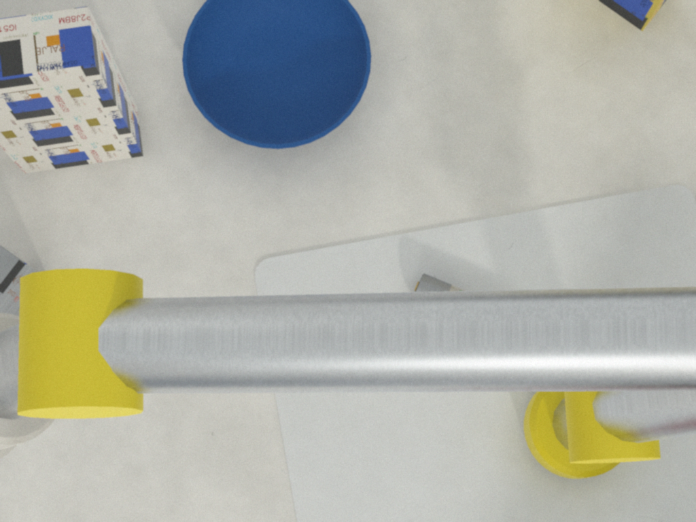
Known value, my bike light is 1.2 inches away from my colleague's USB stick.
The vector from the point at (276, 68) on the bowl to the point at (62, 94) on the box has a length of 7.9 inches.
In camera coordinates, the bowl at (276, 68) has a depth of 36 inches.
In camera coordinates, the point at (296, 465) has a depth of 33.6 inches.
